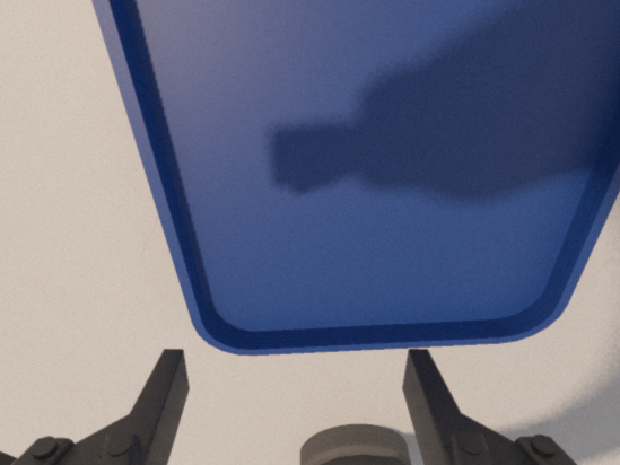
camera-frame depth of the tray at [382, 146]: 192 millimetres.
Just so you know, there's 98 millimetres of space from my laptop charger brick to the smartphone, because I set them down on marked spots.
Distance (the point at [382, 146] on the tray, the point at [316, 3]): 63 millimetres.
